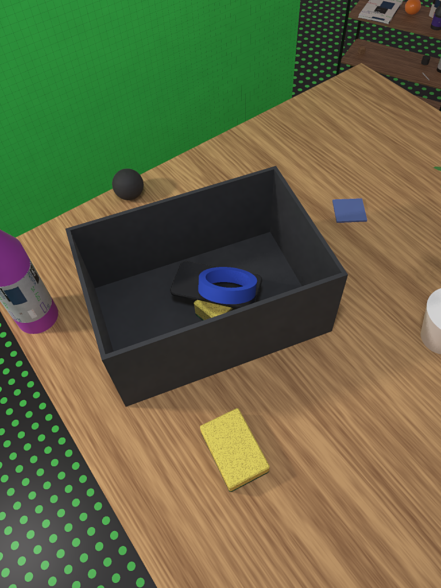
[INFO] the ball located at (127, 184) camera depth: 105 centimetres.
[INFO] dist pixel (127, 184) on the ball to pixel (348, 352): 56 centimetres.
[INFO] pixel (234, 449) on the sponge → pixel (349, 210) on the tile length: 56 centimetres.
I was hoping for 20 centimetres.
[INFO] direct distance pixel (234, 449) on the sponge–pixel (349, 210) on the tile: 56 centimetres.
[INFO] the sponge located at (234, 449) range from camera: 76 centimetres.
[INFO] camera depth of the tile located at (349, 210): 106 centimetres.
